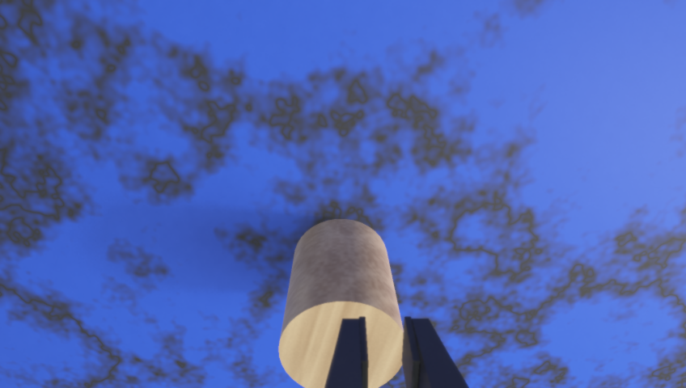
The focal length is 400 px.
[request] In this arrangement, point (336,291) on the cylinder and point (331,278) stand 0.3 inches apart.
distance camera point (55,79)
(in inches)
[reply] Around 6 inches.
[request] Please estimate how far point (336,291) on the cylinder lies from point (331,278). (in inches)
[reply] 0.3 inches.
